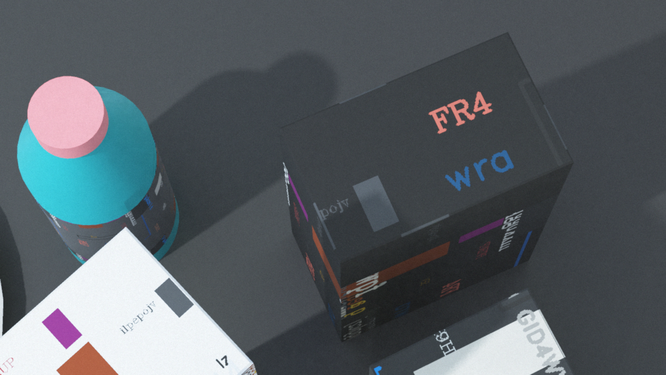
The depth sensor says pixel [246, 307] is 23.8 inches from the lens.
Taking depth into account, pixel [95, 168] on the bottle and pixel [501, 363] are 5.6 inches apart.
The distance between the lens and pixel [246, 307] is 23.8 inches.
